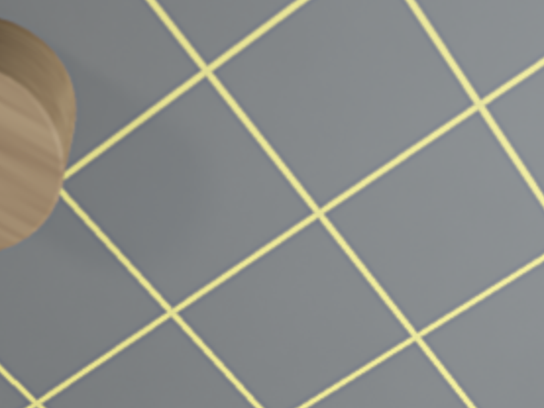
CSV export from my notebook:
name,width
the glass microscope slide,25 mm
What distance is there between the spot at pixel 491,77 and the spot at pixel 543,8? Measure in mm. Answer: Measured point to point, the spot at pixel 491,77 and the spot at pixel 543,8 are 17 mm apart.
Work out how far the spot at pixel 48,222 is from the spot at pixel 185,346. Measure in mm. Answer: As the crow flies, the spot at pixel 48,222 to the spot at pixel 185,346 is 44 mm.
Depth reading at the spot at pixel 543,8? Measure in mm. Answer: Relative to the camera, the spot at pixel 543,8 sits at a depth of 218 mm.
